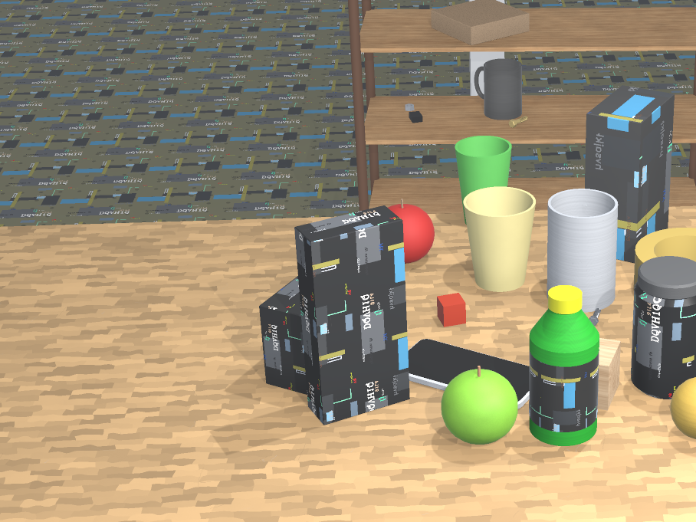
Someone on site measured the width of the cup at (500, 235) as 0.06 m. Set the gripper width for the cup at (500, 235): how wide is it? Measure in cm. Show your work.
True size = 6.0 cm, as given
There's nothing to calculate: the width is 6.0 cm.
